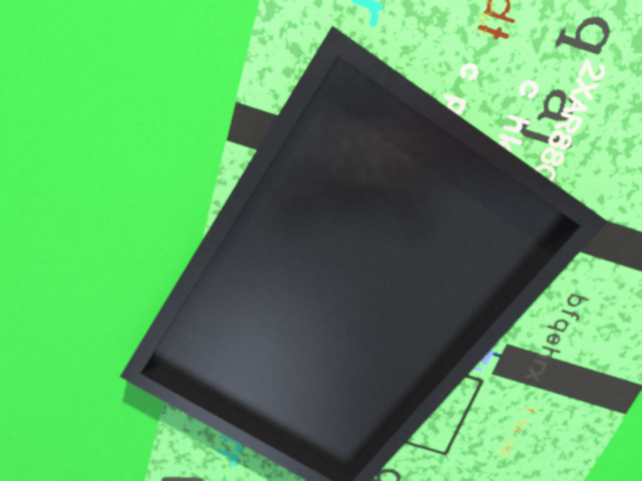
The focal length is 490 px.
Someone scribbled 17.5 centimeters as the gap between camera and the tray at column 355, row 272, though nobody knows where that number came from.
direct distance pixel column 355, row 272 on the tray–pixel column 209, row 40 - 11.1 centimeters
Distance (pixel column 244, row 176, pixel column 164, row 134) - 4.1 centimeters
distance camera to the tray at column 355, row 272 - 21.3 centimeters
